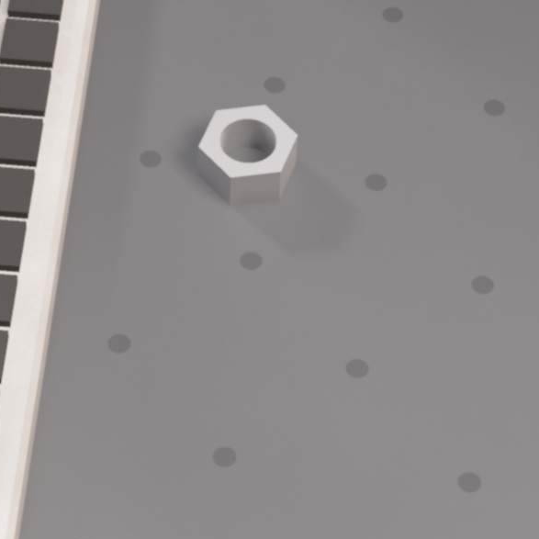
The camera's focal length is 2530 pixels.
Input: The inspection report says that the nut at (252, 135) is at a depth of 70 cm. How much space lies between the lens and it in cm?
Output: 70 cm
